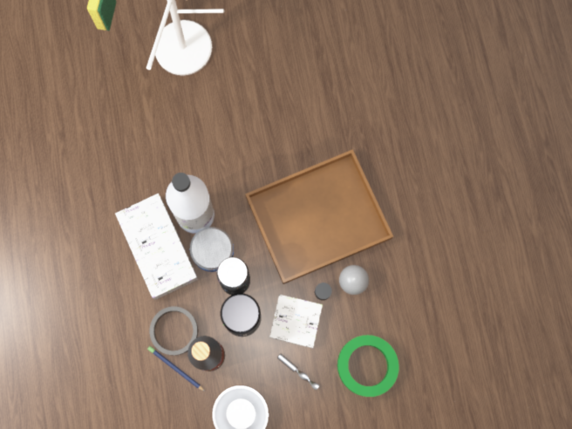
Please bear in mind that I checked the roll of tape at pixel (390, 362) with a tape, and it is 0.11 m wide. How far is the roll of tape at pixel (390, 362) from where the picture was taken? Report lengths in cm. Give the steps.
True size ≈ 11.0 cm (your figure)
Edge pixels: (346, 344), (390, 387)
Size in pixels = √((390 - 346)² + (387 - 344)²) = 62 px
Focal length ≈ 880 px
Depth = focal length × true size / size in pixels = 880 × 11.0 / 62 = 156.1 cm
